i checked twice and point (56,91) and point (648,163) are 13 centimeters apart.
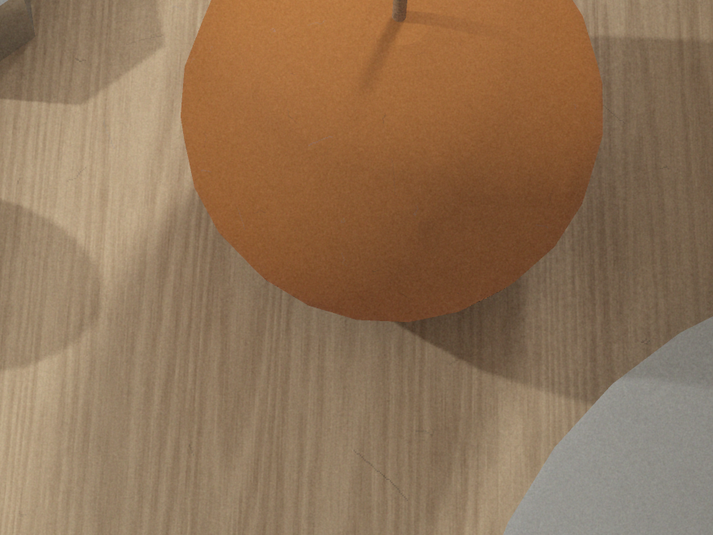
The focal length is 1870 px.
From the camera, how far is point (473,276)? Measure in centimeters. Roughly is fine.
roughly 35 centimeters

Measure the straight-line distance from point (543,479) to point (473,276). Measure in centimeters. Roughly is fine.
roughly 4 centimeters

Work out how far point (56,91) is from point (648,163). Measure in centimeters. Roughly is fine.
13 centimeters

